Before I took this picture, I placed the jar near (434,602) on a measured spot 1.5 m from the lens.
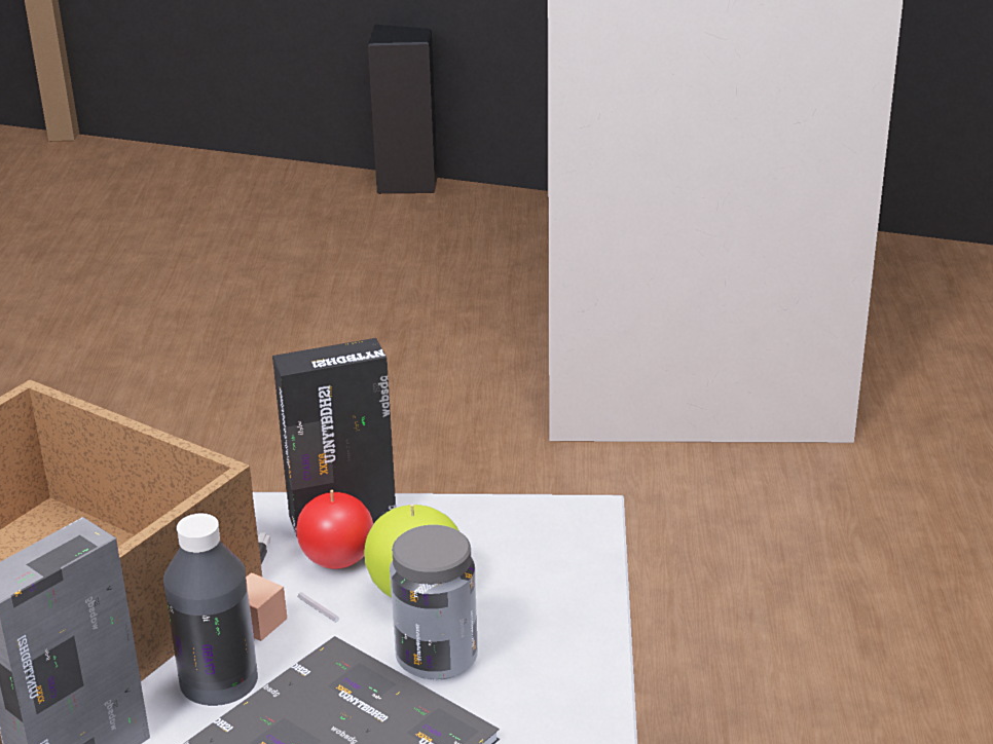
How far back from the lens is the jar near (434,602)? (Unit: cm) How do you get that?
Distance from the camera ≈ 150.0 cm (your figure)
Answer: 150.0 cm
